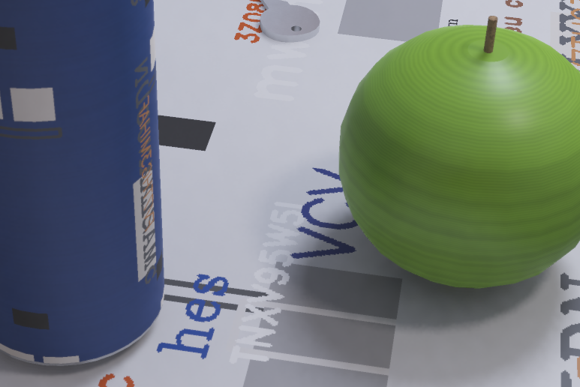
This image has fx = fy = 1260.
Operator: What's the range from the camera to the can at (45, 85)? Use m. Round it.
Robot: 0.28 metres from the camera.
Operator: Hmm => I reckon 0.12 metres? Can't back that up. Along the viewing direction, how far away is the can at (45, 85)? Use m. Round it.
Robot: Estimated at 0.28 metres.
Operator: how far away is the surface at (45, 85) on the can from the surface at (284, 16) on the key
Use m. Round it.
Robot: It's about 0.21 metres.
